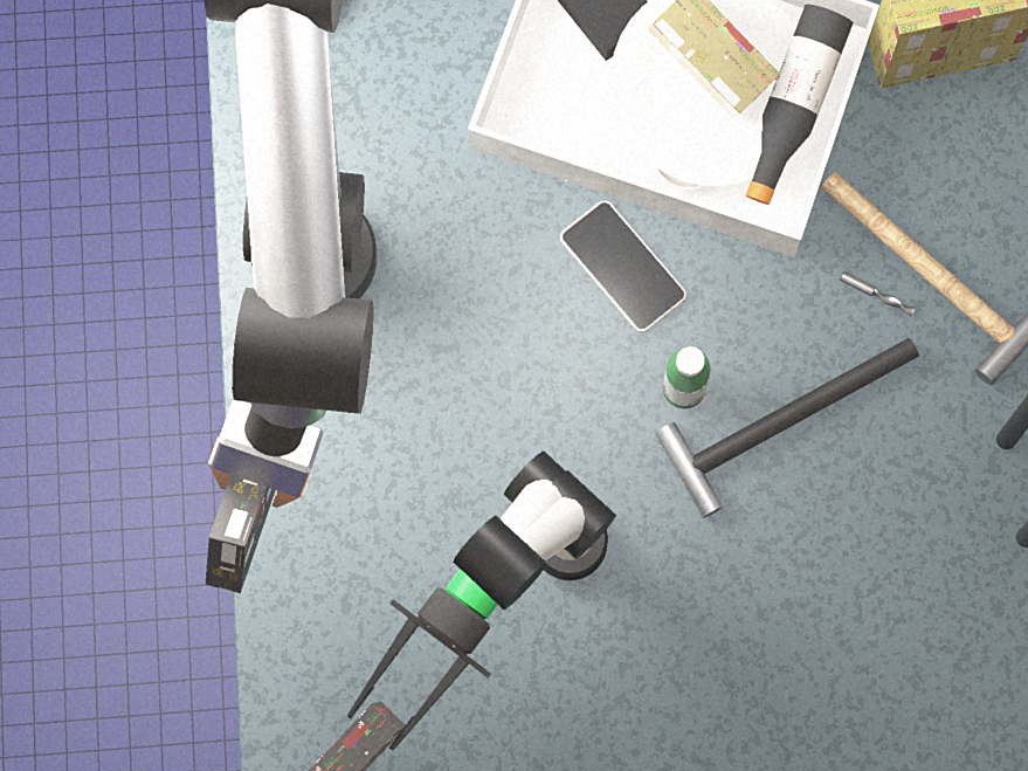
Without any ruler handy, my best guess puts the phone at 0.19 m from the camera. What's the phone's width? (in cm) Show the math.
Distance ≈ 334.0 cm
Edges: (598, 287), (646, 246)
Apparent span = √((646 - 598)² + (287 - 246)²) = 63 px
Focal length ≈ 2890 px
Physical span = distance · apparent span / focal length = 334.0 · 63 / 2890 = 7.3 cm
